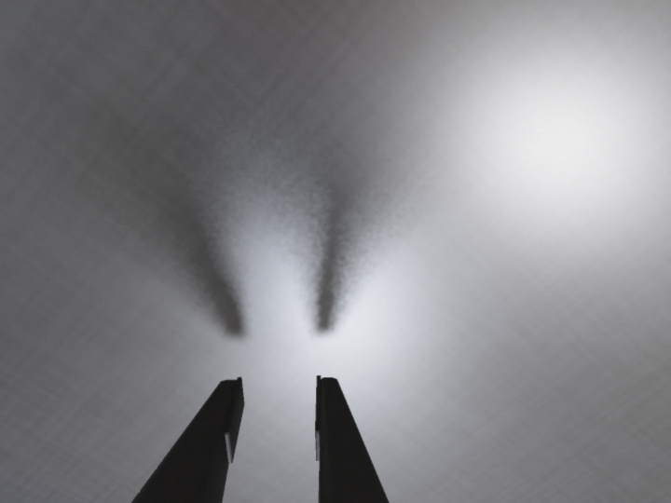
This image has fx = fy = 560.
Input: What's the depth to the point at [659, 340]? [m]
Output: 0.11
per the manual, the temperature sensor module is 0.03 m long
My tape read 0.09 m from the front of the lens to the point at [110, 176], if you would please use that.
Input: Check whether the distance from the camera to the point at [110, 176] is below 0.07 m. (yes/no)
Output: no
